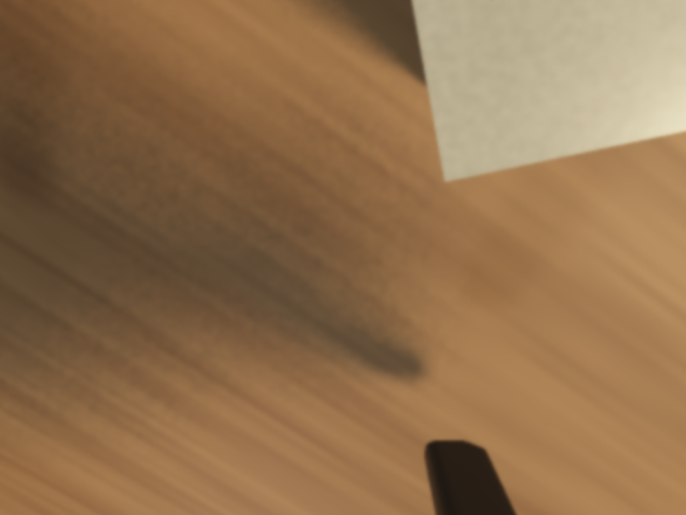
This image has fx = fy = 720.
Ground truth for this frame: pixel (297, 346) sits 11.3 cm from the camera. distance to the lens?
11.3 cm
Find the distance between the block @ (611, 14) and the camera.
5.7 cm
